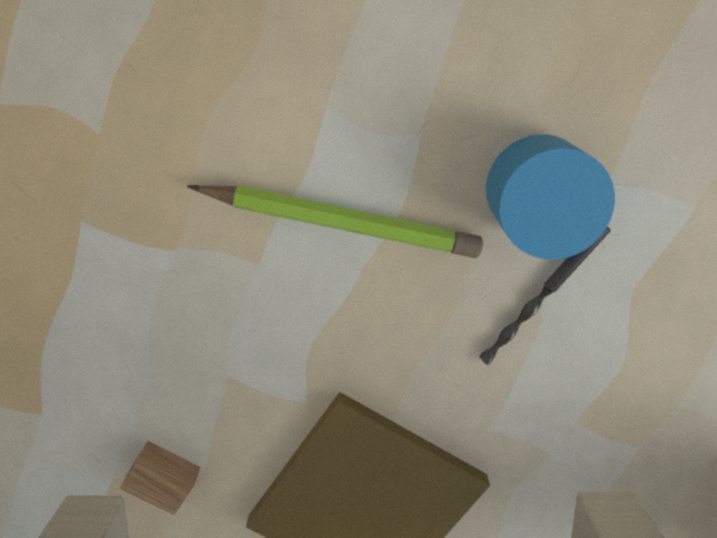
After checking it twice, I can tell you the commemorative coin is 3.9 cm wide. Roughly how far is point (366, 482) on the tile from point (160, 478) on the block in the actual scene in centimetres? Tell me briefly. ~10 cm
